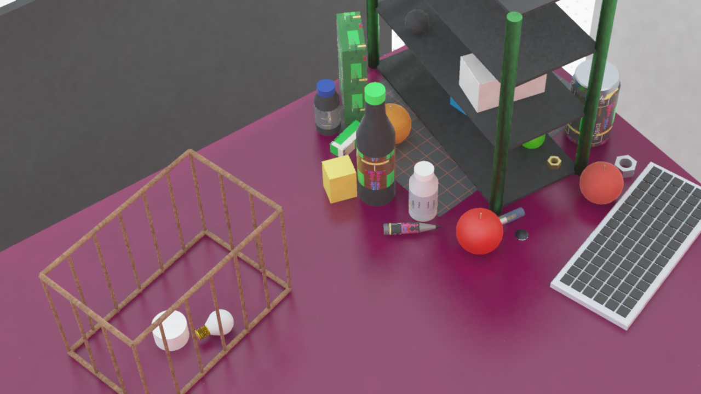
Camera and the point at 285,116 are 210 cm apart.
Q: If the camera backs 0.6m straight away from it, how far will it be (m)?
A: 2.7
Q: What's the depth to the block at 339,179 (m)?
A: 1.93
